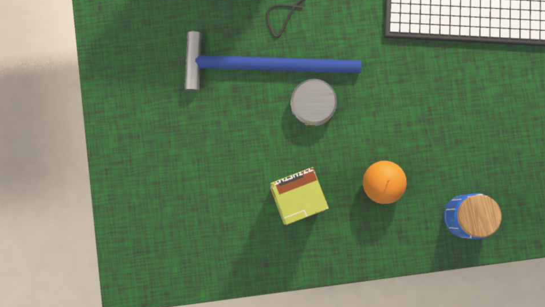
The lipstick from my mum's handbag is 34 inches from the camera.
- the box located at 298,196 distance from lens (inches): 43.1
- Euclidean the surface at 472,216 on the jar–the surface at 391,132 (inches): 8.7
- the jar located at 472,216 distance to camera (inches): 47
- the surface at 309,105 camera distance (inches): 50.2
